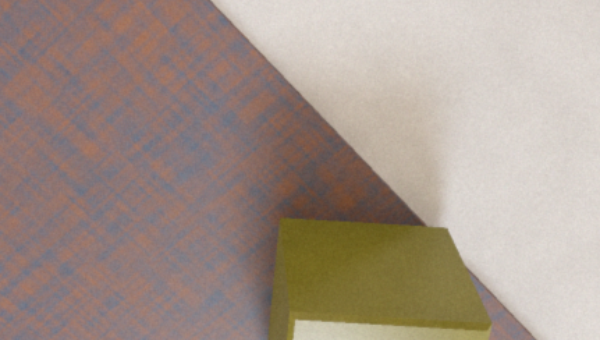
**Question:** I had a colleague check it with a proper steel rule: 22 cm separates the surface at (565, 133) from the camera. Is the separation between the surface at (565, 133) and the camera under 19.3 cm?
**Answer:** nope

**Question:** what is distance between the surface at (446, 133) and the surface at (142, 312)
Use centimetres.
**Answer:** about 9.5 cm

